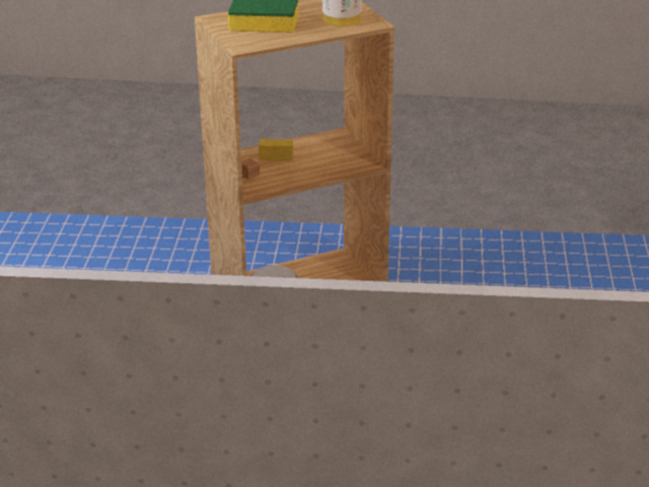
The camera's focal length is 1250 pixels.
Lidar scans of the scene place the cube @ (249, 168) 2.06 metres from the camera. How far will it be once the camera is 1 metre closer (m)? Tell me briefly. That comes to 1.06 metres.
